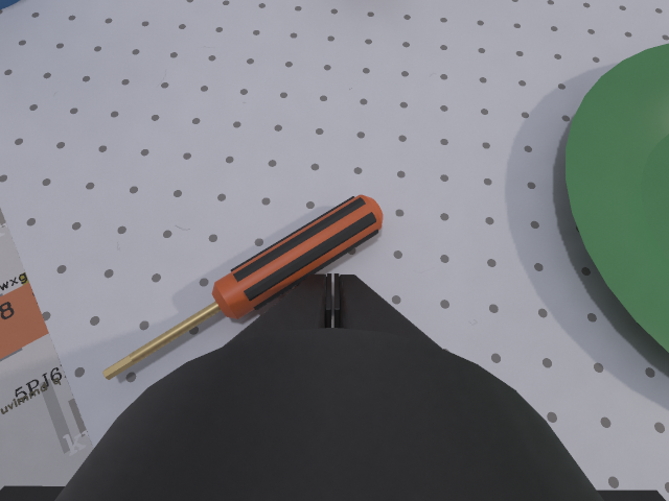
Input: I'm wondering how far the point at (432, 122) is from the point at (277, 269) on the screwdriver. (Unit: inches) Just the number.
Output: 4.1
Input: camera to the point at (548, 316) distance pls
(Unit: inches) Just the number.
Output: 6.6
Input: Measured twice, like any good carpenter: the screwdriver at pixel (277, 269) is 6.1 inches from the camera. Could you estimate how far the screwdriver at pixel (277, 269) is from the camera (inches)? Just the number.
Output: 6.1
